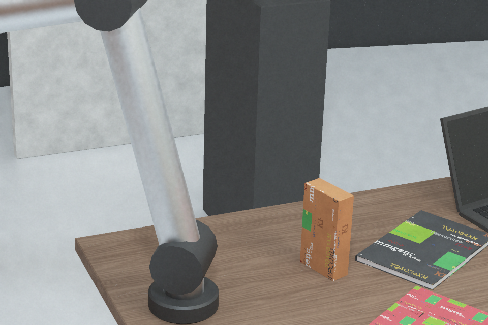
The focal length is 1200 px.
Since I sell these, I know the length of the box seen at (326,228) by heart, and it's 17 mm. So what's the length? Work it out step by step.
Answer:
17 mm can't be right, so I'll go by the picture.
Depth ≈ 217.6 cm
Edges: (322, 275), (329, 183)
Apparent span = √((329 - 322)² + (275 - 183)²) = 92 px
Physical span = depth · apparent span / focal length = 217.6 · 92 / 1200 = 16.7 cm
